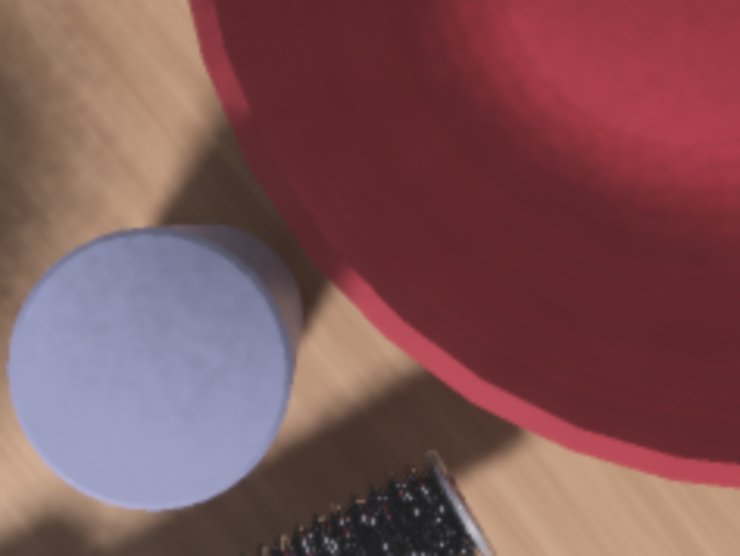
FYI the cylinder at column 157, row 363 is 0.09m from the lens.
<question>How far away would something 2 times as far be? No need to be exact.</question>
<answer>It works out to 0.18m.</answer>
